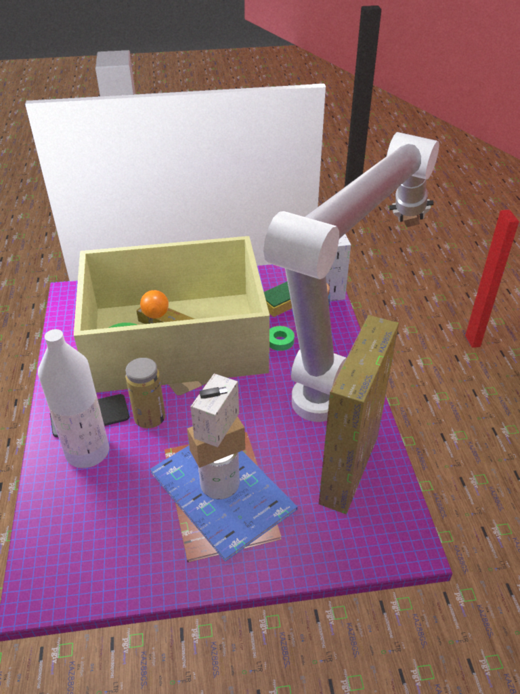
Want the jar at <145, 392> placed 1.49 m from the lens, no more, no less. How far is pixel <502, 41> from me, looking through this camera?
3.86 m
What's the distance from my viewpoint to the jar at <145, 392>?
1.29 m
